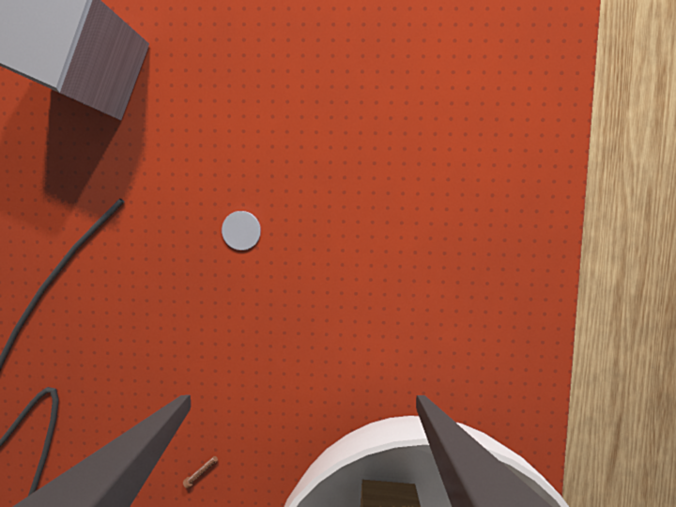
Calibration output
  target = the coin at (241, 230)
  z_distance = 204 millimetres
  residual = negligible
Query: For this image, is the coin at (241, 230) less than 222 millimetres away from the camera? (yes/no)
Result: Yes
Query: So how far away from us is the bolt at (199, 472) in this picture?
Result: 214 millimetres
